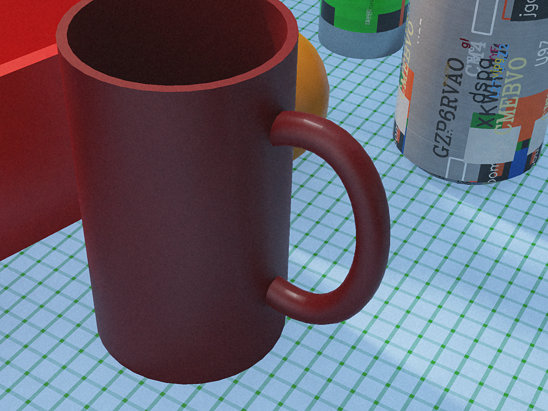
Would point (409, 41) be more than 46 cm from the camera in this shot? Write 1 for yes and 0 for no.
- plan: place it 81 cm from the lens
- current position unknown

0

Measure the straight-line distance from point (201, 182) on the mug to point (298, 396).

My estimate is 8.9 cm.

